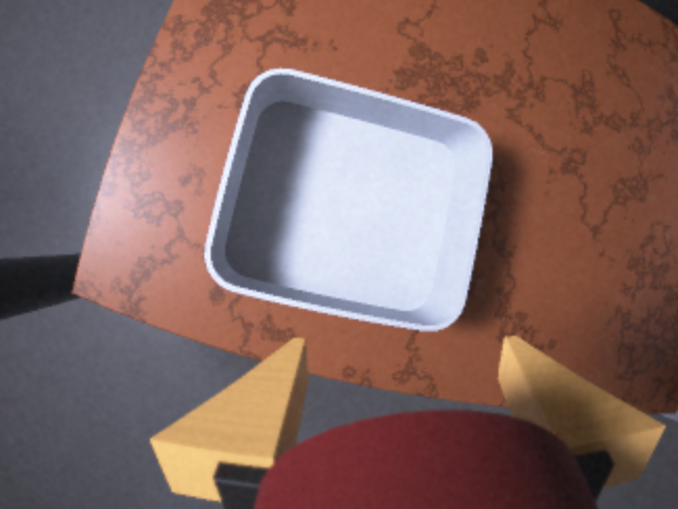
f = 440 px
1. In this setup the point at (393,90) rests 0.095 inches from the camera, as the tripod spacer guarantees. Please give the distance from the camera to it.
About 17.4 inches, going by the photo. Is 0.095 inches a typo?
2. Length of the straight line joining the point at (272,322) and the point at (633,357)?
approximately 18.4 inches
